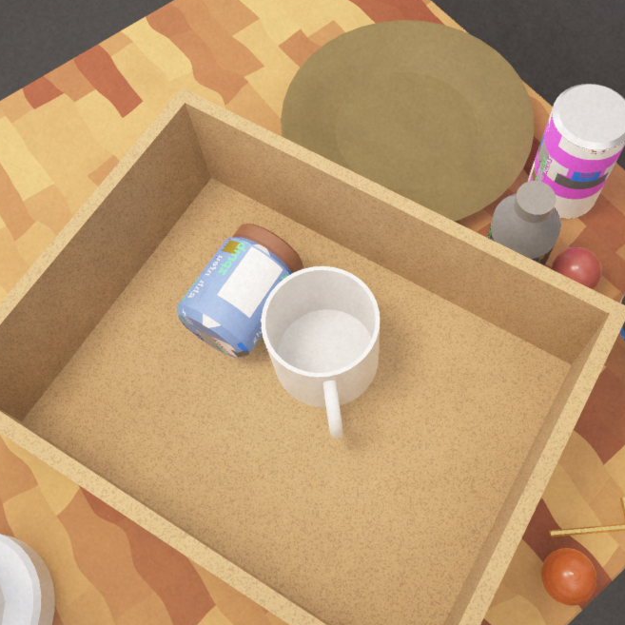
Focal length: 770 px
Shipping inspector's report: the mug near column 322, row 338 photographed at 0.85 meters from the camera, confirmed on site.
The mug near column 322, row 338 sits 0.85 meters from the camera.
